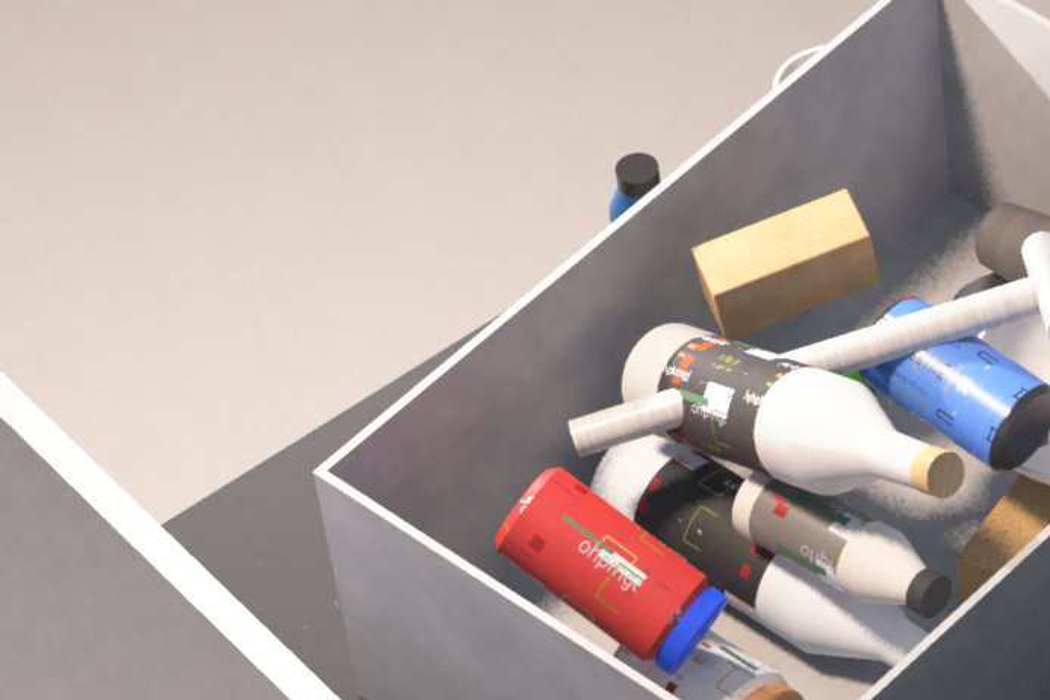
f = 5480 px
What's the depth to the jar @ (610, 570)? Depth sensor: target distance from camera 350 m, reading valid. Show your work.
350 m can't be right, so I'll go by the picture.
Physical span ≈ 14.4 cm
Edge pixels: (518, 502), (701, 639)
Span in the image = √((701 − 518)² + (639 − 502)²) = 229 px
Depth = focal length × physical span / span in the image = 5480 × 14.4 / 229 = 344.6 cm
